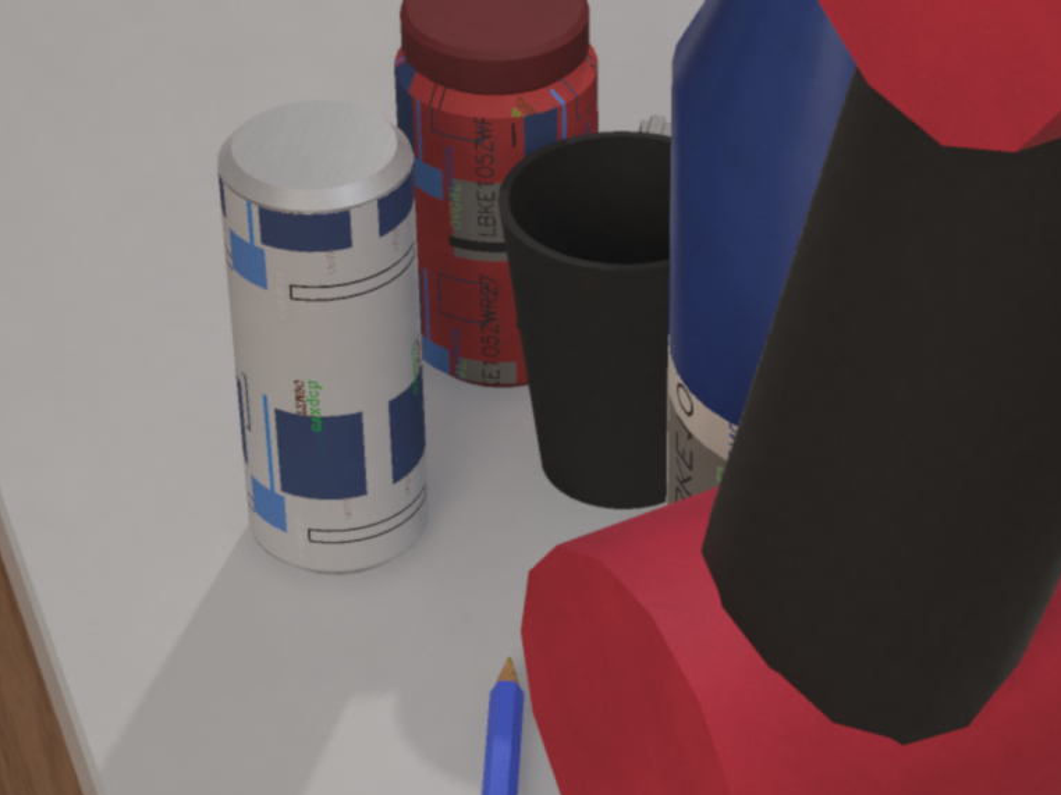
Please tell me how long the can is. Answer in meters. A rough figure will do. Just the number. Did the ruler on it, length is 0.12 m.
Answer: 0.12
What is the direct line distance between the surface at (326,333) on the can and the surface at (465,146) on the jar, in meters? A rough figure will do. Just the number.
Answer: 0.08
